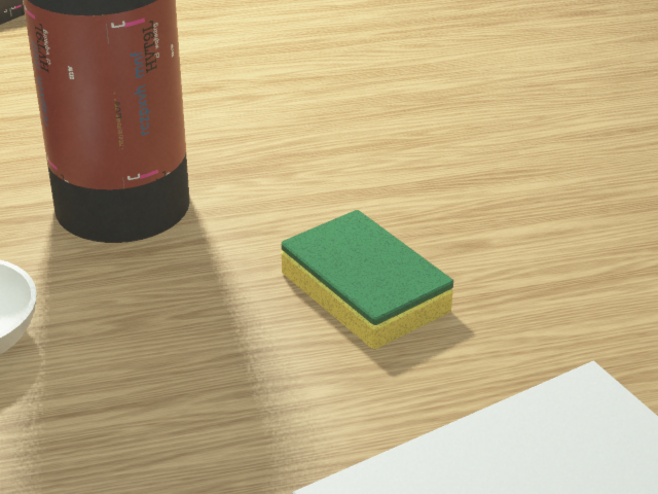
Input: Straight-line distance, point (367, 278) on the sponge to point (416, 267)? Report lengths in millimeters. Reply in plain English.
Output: I'd say 31 mm.
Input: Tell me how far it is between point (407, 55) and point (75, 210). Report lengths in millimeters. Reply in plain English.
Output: Roughly 335 mm.
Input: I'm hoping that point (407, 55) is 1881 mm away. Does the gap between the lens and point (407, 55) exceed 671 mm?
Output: yes
